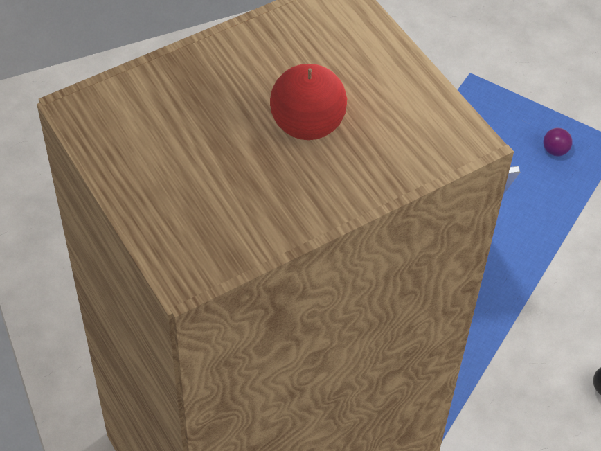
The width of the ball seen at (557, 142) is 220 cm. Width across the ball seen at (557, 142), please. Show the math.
220 cm can't be right, so I'll go by the picture.
Depth: about 176.2 cm
Edge pixels: (543, 142), (572, 142)
Size in pixels = 572 - 543 = 29 px
Focal length: about 1270 px
Real size = depth * size in pixels / focal length = 176.2 * 29 / 1270 = 4.0 cm
